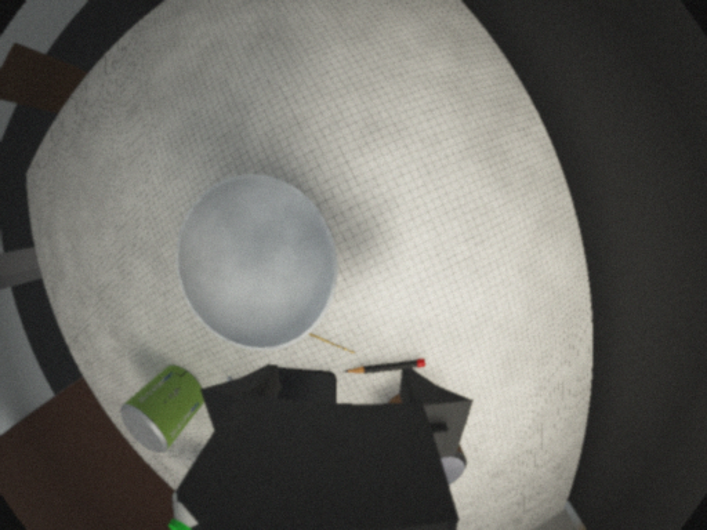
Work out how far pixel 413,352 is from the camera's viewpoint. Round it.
28cm
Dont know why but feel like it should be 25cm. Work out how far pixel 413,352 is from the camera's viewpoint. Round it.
28cm
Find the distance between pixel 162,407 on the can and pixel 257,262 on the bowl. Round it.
21cm
